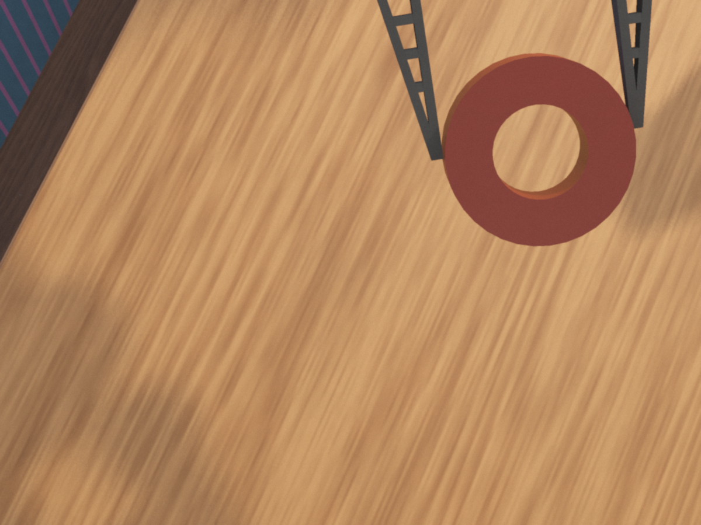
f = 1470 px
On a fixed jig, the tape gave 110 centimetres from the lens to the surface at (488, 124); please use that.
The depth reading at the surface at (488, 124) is 110 centimetres.
